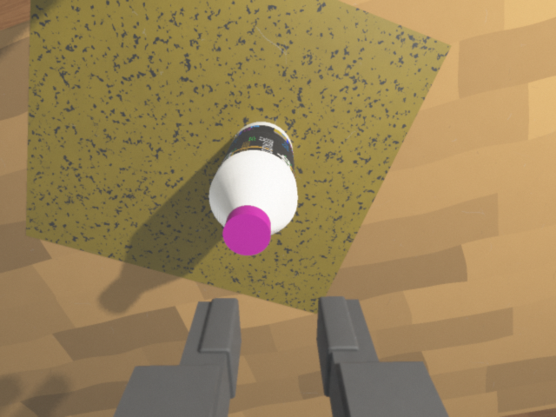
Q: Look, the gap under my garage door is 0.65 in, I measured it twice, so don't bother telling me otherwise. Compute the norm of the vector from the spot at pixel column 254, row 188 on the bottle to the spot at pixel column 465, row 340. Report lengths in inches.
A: 17.2
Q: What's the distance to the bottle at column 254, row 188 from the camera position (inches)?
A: 9.2
